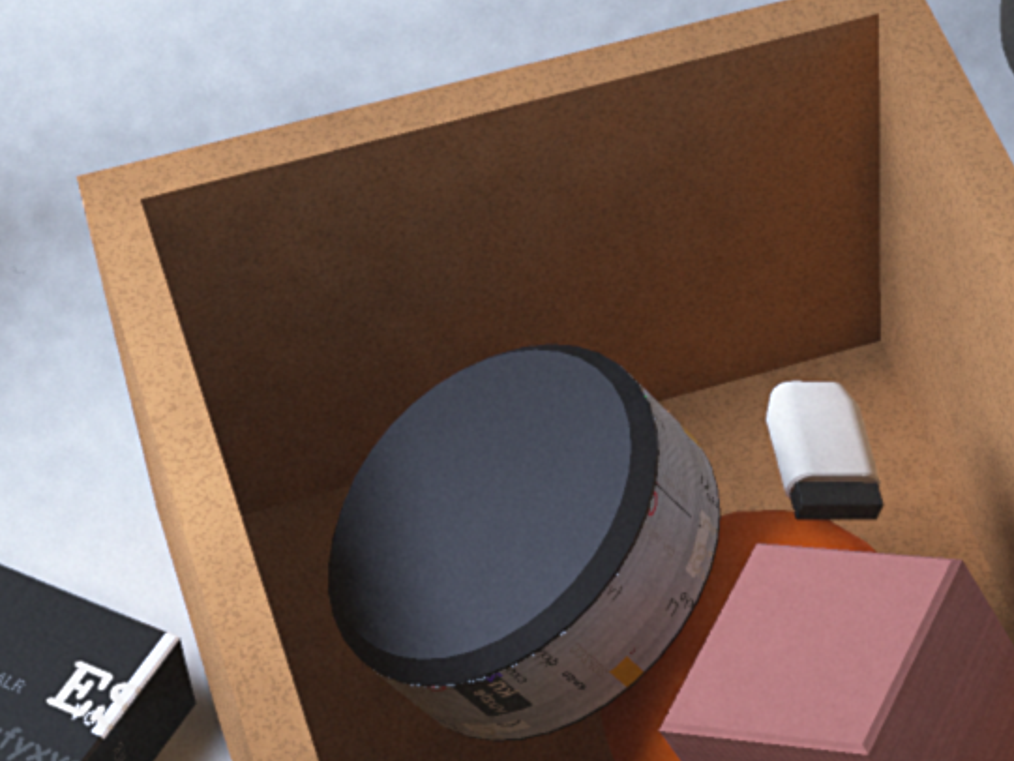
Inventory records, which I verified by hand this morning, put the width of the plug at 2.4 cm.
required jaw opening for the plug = 2.4 cm
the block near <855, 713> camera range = 80 cm
